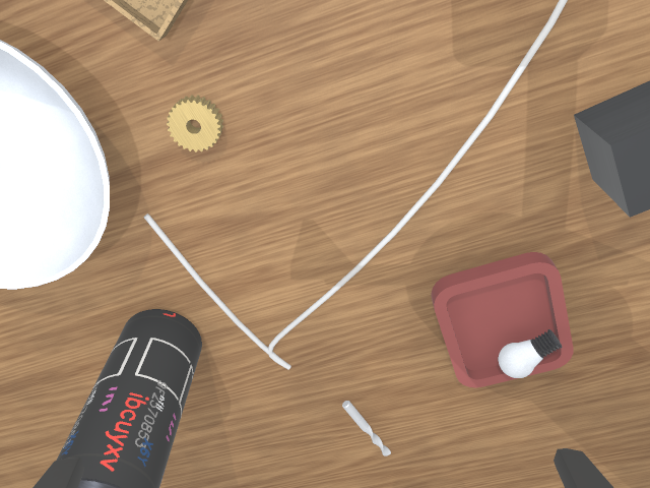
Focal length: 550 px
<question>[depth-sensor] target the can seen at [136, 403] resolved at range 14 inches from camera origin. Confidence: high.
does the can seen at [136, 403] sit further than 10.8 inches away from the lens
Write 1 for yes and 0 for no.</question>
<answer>1</answer>
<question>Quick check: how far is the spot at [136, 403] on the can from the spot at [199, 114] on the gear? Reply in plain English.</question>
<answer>Straight-line distance, the spot at [136, 403] on the can to the spot at [199, 114] on the gear: 7.5 inches.</answer>
